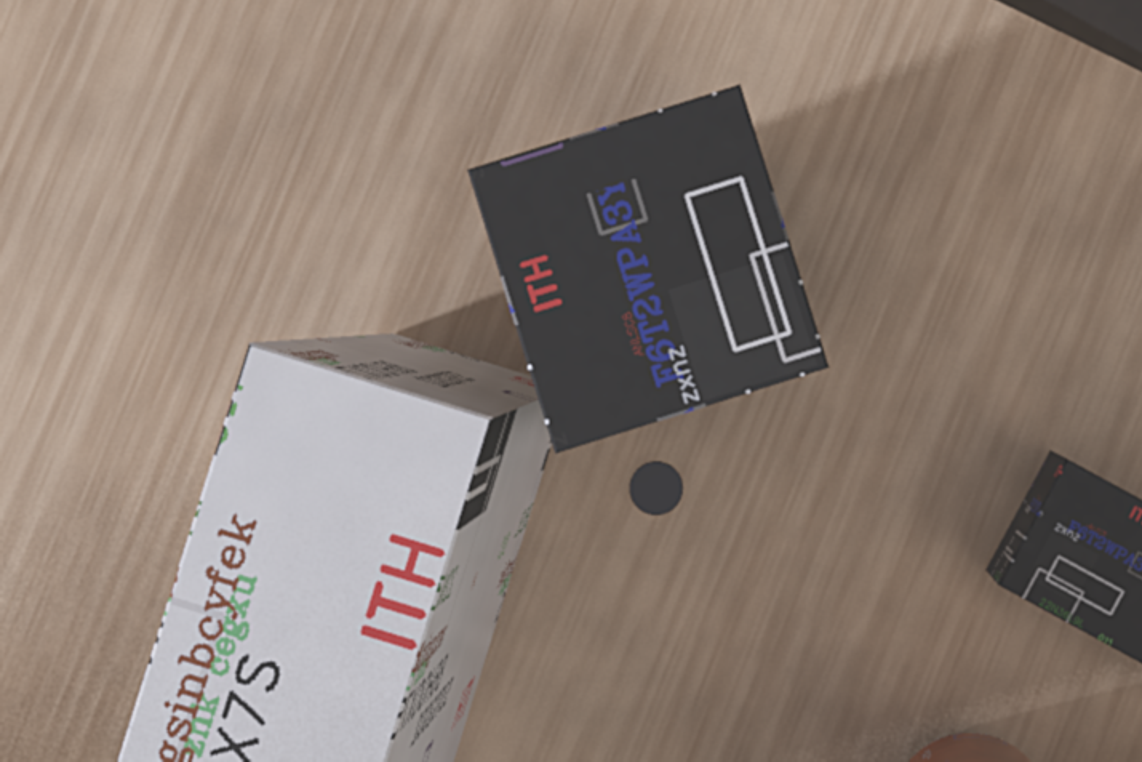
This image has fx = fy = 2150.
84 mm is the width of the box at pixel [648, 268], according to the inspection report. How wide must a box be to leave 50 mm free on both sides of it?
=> 184 mm
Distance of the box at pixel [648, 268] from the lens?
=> ~632 mm
